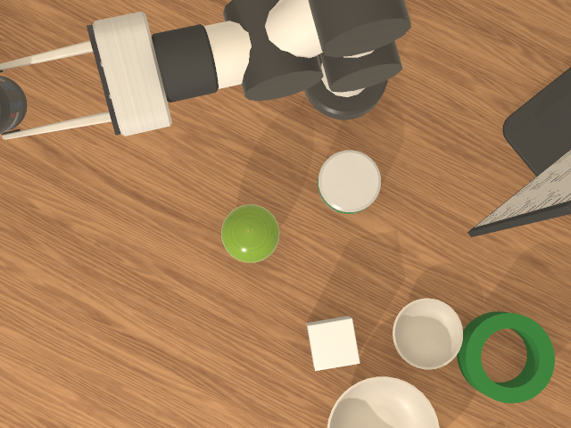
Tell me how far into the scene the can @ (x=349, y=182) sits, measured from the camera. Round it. It's 94 centimeters away.
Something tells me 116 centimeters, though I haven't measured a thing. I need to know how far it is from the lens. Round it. Estimated at 94 centimeters.
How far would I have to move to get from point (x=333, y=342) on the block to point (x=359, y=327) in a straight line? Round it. About 7 centimeters, straight-line.
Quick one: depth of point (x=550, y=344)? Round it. Estimated at 91 centimeters.
